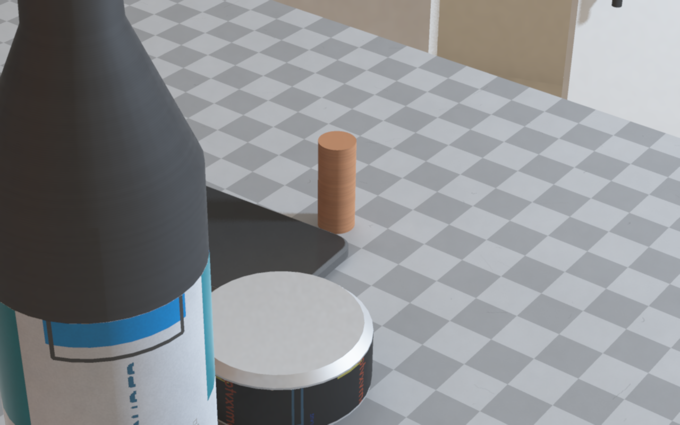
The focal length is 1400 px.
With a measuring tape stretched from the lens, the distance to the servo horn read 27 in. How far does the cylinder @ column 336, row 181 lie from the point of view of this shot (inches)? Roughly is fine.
29
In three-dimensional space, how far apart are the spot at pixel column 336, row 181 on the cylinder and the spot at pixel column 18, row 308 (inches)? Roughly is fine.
12
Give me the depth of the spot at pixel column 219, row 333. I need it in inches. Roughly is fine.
25
